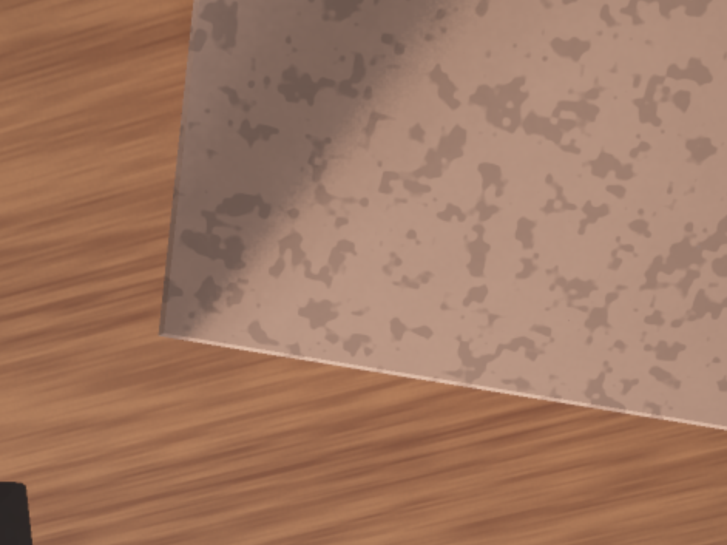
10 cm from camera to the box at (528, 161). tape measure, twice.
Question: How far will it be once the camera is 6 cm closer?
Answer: 4 cm

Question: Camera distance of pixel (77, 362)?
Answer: 16.9 cm

